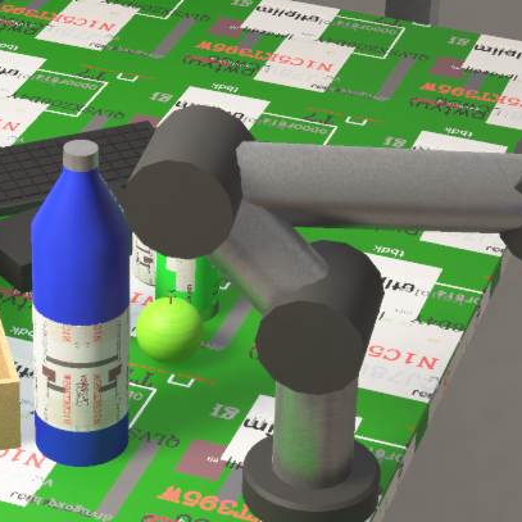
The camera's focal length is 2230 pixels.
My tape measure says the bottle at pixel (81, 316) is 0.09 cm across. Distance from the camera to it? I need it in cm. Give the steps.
0.09 cm can't be right, so I'll go by the picture.
Actual size ≈ 8.7 cm
Edge pixels: (32, 303), (130, 303)
Size in pixels = 130 - 32 = 98 px
Distance from the camera = focal length · actual size / size in pixels = 2230 · 8.7 / 98 = 198.0 cm
